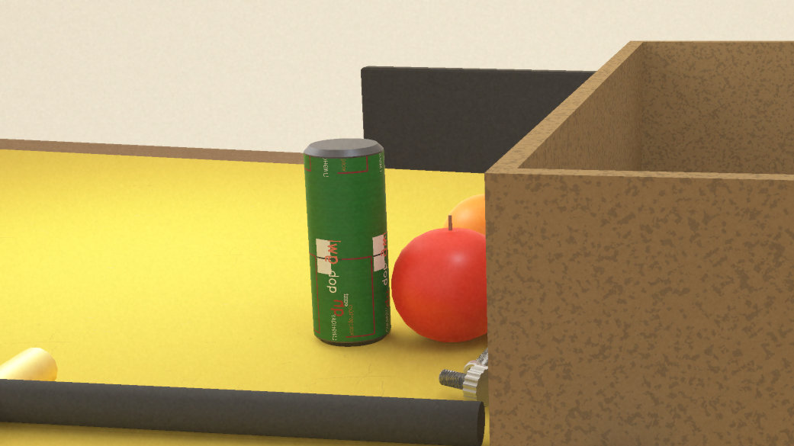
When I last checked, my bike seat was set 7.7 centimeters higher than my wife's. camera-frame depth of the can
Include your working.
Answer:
Real size ~ 5.1 cm
Opposite edges: (309, 244), (387, 240)
Size in the image = sqrt((387 - 309)**2 + (244 - 240)**2) = 78 px
Focal length ~ 1290 px
Distance = focal length * real size / size in the image = 1290 * 5.1 / 78 = 84.3 cm
